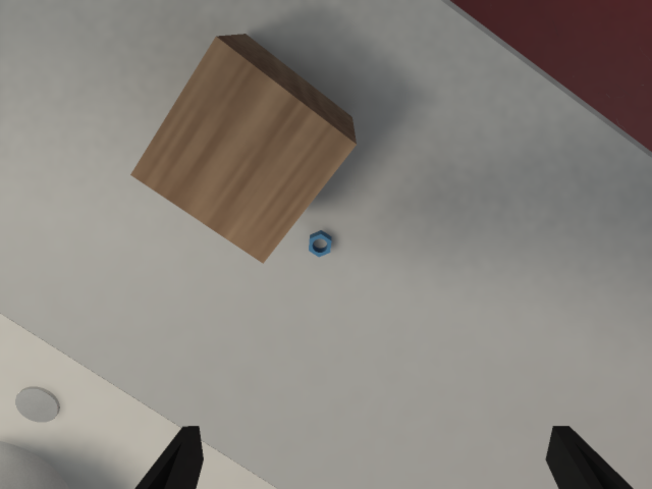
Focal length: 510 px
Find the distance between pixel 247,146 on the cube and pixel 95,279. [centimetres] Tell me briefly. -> Around 12.3 centimetres, point to point.
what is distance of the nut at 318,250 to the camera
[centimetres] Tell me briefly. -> Roughly 22.6 centimetres from the viewpoint.
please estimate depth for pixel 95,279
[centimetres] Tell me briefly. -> 23.7 centimetres, roughly.
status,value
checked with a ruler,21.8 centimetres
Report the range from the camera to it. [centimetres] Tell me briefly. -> I'll go with the given 21.8 centimetres.
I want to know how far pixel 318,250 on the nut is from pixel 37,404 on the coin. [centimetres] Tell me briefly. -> It comes to 15.7 centimetres.
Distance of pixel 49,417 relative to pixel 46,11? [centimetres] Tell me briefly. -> 18.1 centimetres
